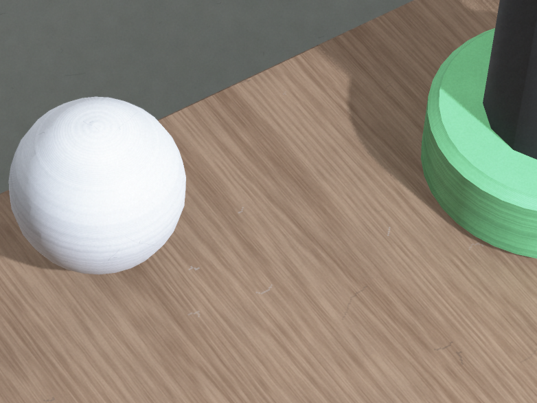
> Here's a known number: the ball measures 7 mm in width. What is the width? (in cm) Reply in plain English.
About 7 cm, going by the photo. Is 7 mm a typo?
